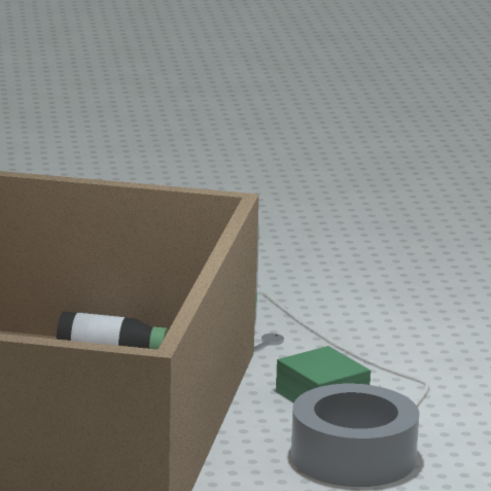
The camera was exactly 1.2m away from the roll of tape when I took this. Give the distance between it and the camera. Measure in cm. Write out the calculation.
Depth ≈ 120.0 cm (given)
There's nothing to calculate: the depth is 120.0 cm.
